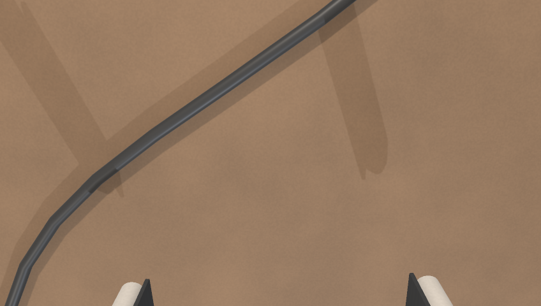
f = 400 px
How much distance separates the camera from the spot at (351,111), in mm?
131 millimetres
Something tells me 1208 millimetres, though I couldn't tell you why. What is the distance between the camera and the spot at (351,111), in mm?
131 millimetres
